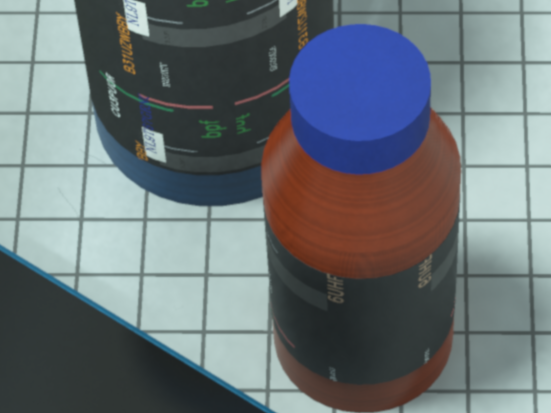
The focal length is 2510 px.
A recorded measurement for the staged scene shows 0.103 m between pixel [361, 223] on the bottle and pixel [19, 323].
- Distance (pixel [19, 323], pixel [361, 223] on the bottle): 0.103 m
